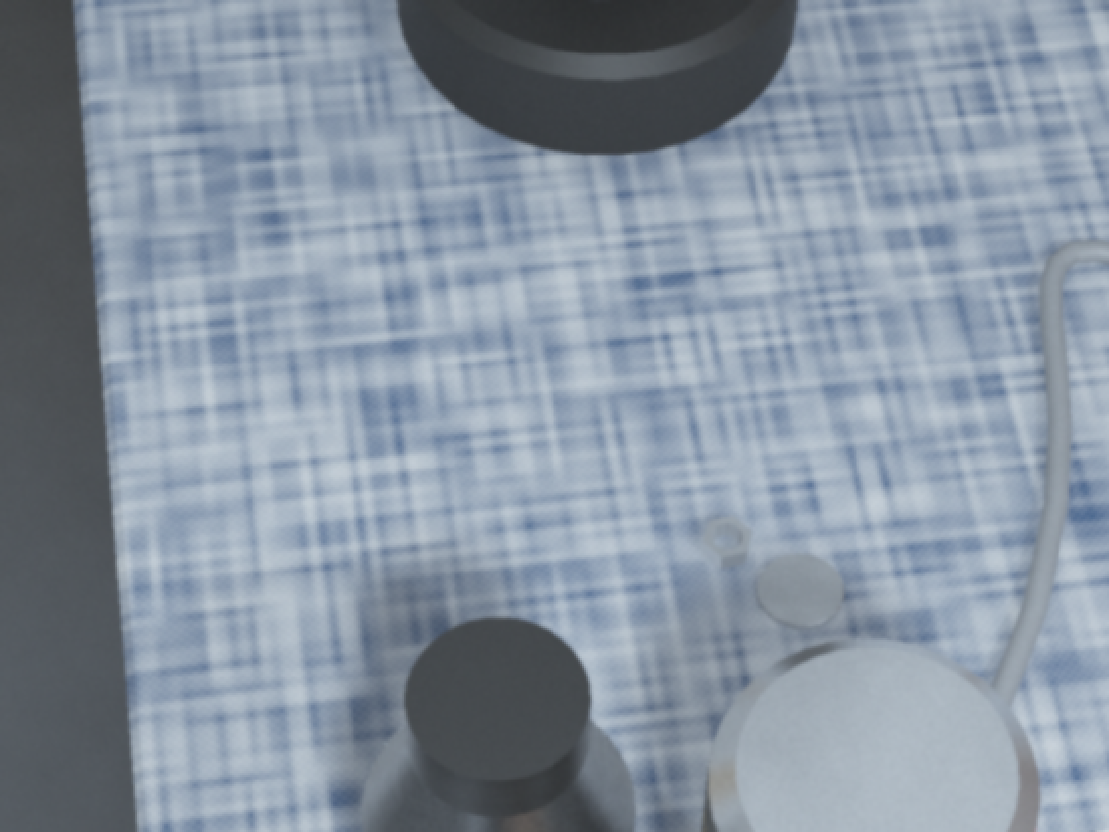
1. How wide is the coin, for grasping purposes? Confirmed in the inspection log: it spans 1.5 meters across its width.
Roughly 0.018 meters. The 1.5 meters figure must have the wrong number or unit.
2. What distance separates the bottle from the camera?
Depth: 0.476 meters.
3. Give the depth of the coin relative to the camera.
It's roughly 0.64 meters from the lens.
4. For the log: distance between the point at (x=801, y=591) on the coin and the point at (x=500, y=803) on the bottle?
About 0.173 meters apart.
